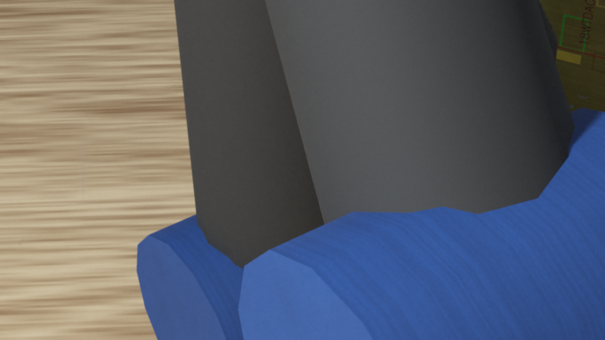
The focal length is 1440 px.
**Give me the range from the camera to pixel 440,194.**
362 mm

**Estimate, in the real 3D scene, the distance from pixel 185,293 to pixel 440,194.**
283 mm

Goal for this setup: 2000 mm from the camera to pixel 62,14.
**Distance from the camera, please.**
1033 mm

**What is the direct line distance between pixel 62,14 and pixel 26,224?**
218 mm

